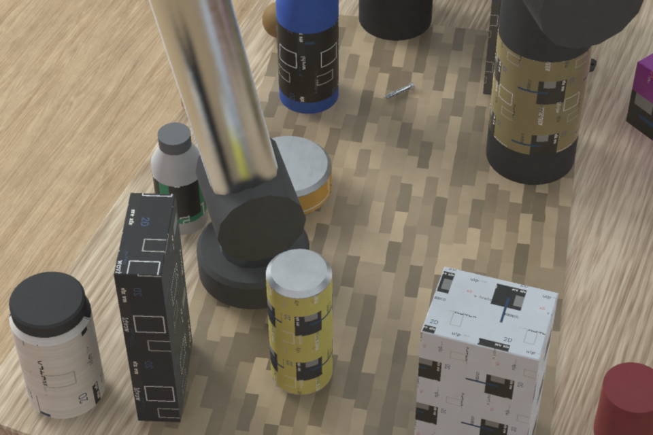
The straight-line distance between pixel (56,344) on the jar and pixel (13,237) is 1423 millimeters.
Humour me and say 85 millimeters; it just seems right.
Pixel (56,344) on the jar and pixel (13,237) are 1423 millimeters apart.
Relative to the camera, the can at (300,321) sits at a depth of 1160 millimeters.
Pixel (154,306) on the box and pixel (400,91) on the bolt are 485 millimeters apart.
